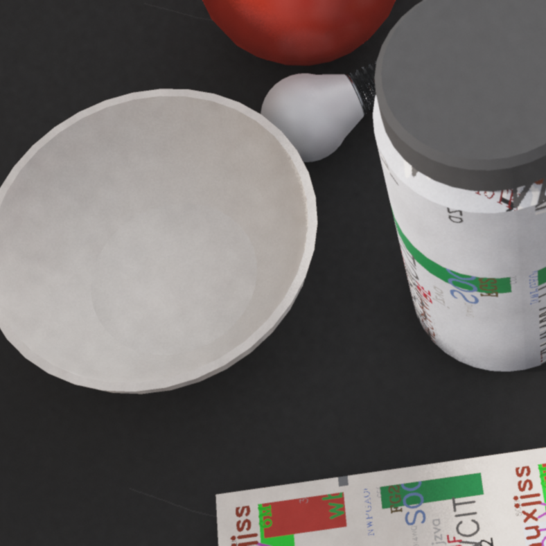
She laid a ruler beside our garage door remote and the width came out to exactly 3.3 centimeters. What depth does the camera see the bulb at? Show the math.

Actual size: about 2.6 cm
Edge pixels: (305, 73), (353, 126)
Size in pixels = sqrt((353 - 305)^2 + (126 - 73)^2) = 72 px
Focal length: about 1380 px
Distance from the camera = focal length * actual size / size in pixels = 1380 * 2.6 / 72 = 49.8 cm
